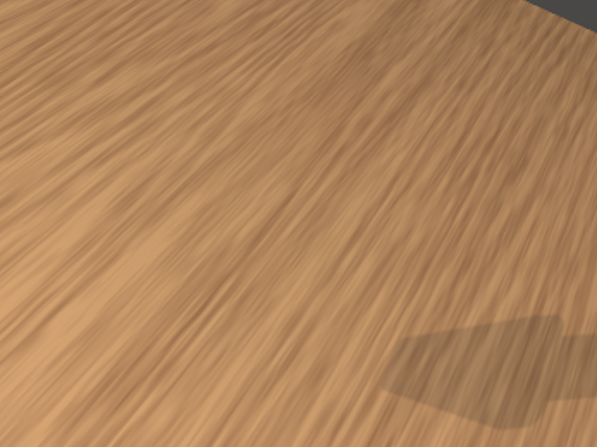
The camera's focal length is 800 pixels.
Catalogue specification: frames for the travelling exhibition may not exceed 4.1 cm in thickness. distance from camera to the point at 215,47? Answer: 39.7 cm, roughly.
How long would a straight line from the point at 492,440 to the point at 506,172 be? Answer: I'd say 15.1 cm.
